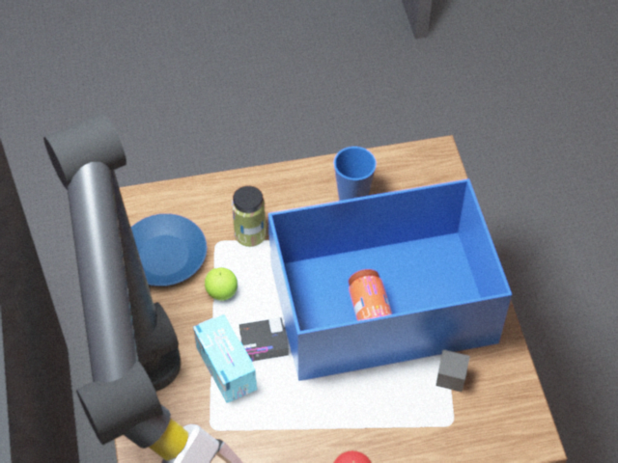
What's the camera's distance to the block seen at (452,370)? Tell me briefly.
In camera coordinates, the block seen at (452,370) has a depth of 2.15 m.
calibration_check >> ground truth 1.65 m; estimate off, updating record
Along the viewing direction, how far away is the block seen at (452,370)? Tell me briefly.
The distance between the lens and the block seen at (452,370) is 1.65 m.
